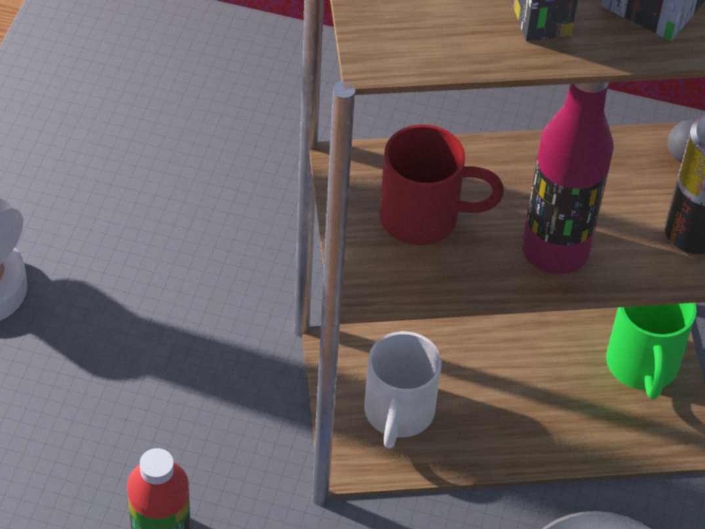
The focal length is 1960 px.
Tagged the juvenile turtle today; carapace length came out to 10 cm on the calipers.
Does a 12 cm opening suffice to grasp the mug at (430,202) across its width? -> yes
